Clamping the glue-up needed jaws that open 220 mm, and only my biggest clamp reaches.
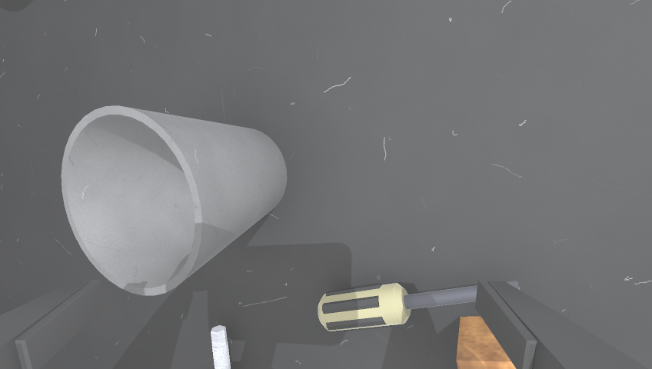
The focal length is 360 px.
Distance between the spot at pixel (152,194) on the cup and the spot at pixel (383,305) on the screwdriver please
122 mm.
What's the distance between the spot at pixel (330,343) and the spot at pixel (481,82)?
154 mm.
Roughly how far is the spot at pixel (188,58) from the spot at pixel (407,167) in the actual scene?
137 mm.
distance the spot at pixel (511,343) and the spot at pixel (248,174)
110 mm.
